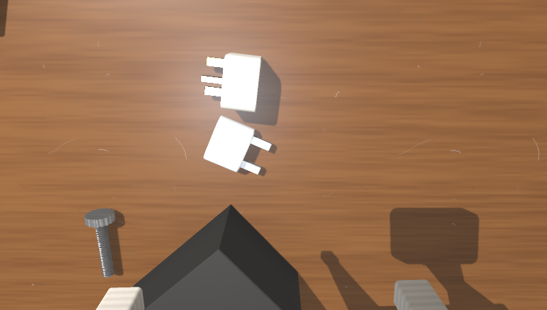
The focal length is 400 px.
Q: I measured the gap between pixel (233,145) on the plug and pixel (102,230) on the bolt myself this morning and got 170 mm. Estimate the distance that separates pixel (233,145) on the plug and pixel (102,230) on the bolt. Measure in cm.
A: 17 cm.
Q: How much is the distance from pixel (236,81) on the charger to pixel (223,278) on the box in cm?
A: ~17 cm.
